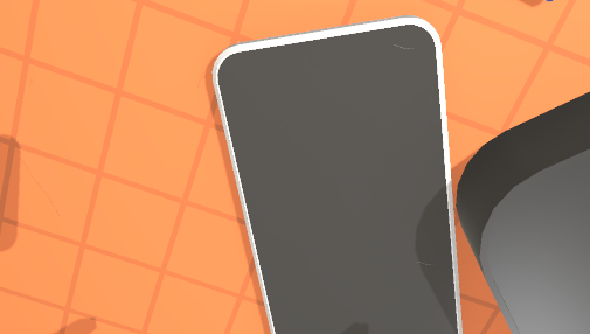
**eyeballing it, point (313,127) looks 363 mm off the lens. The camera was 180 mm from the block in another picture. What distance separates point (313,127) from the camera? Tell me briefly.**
Close to 189 mm.

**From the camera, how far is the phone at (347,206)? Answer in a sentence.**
The camera is 199 mm from the phone at (347,206).

